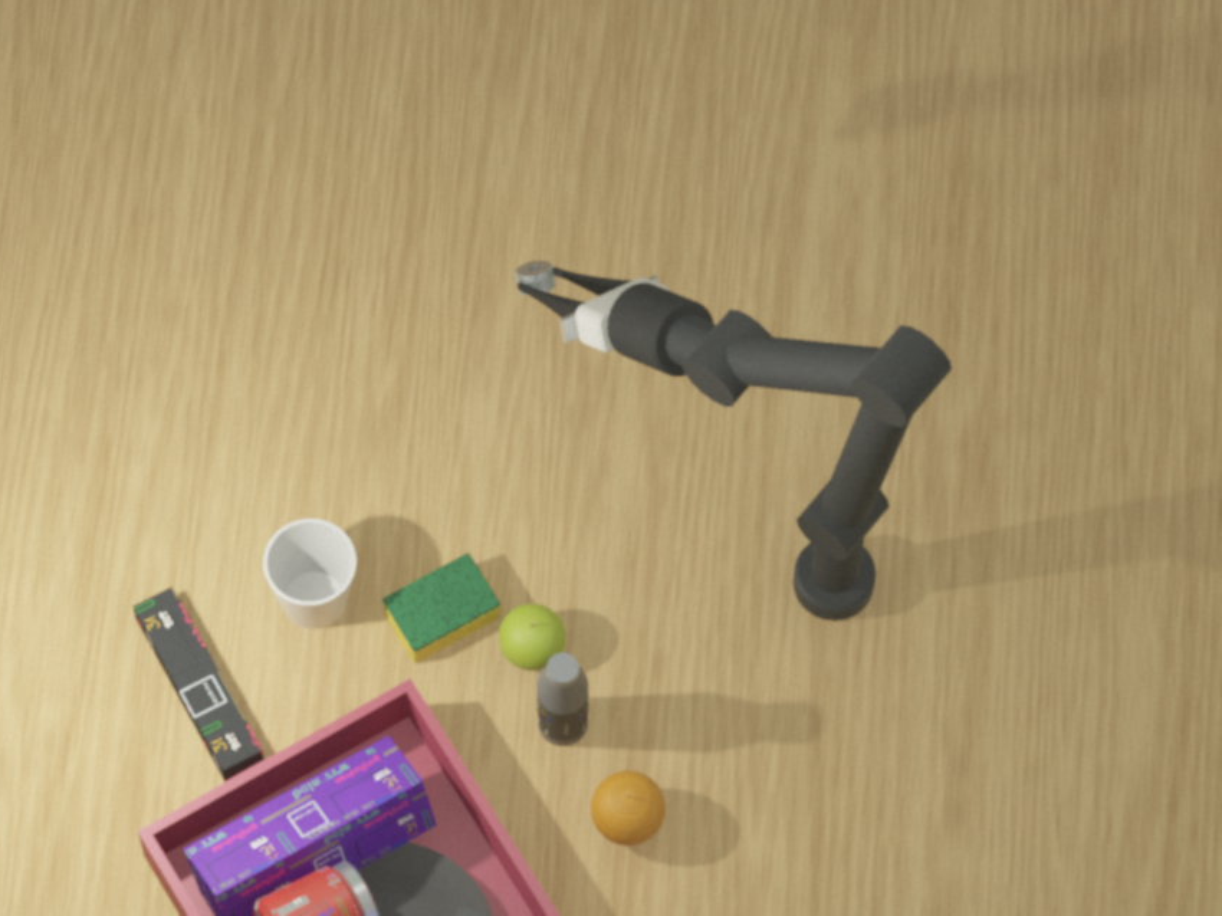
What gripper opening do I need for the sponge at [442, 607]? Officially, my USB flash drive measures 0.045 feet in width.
0.2 feet

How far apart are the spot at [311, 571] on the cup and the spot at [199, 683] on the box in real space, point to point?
0.6 feet

